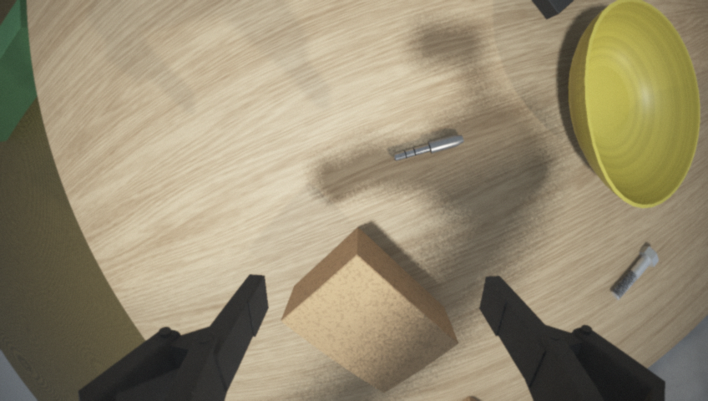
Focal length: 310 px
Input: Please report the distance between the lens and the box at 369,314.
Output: Roughly 8.7 inches
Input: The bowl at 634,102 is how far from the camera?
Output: Roughly 8.6 inches
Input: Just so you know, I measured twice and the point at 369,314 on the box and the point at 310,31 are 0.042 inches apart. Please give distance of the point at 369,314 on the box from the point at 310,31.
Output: That 0.042 inches doesn't fit this picture. I'd estimate 8.9 inches.
